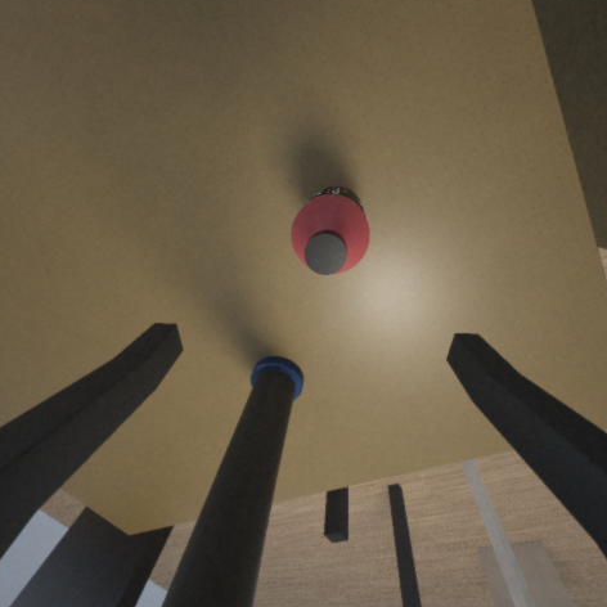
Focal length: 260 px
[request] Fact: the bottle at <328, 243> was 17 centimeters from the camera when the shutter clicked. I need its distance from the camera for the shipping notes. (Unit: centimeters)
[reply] 17 centimeters.
